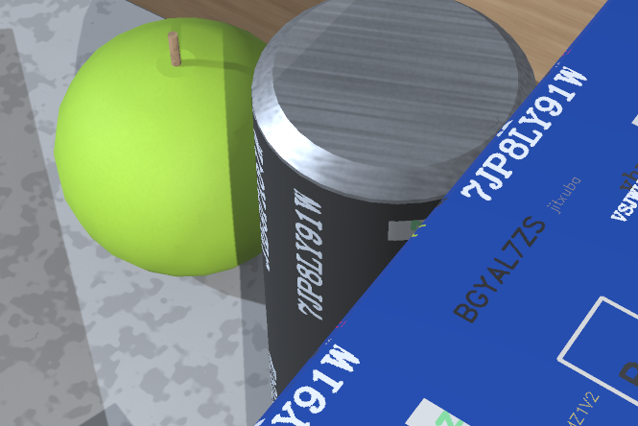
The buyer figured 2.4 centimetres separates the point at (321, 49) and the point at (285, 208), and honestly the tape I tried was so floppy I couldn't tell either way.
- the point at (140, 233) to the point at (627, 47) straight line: 18.4 centimetres
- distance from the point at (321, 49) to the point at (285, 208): 3 centimetres
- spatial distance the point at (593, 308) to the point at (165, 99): 19.6 centimetres
